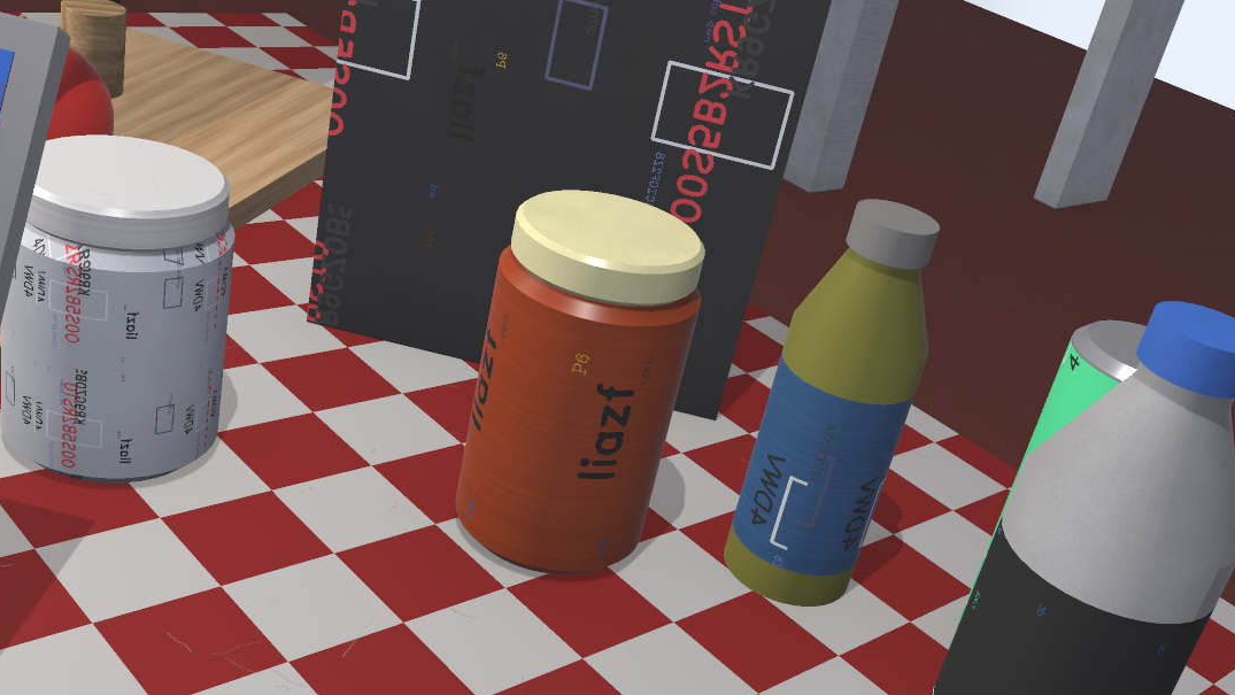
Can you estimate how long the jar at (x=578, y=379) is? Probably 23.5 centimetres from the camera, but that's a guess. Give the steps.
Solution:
Depth ≈ 51.9 cm
Endpoints: (546, 572), (615, 195)
Size in the image = √((615 - 546)² + (572 - 195)²) = 383 px
Focal length ≈ 1440 px
Physical size = depth · size in the image / focal length = 51.9 · 383 / 1440 = 13.8 cm
